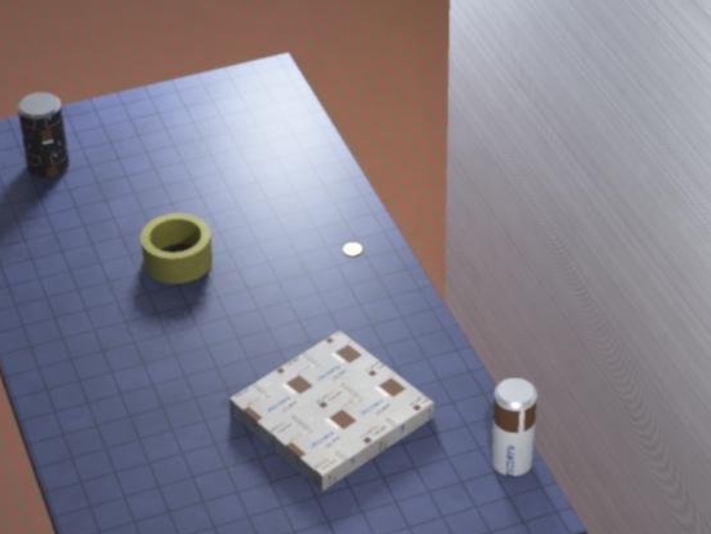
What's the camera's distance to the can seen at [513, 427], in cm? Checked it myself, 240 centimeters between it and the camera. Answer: 240 cm
